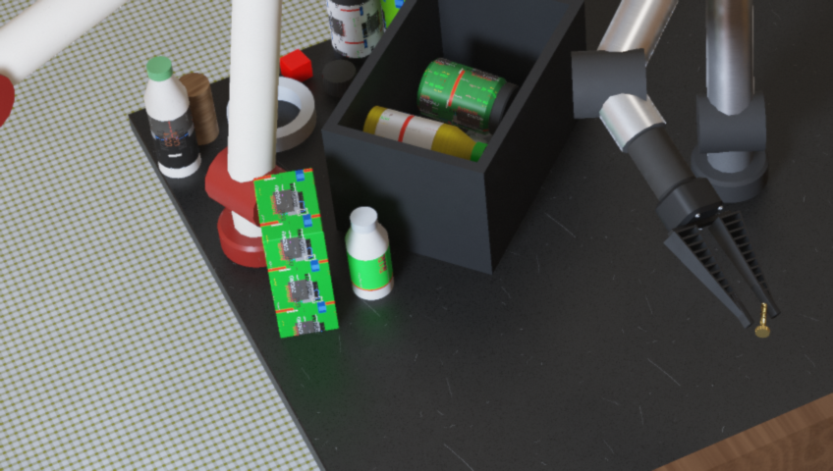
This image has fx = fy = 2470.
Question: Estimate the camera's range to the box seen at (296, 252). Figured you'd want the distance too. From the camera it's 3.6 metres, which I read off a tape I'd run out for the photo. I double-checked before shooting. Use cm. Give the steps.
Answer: Distance from the camera ≈ 360.0 cm (given)
So the depth is 360.0 cm.
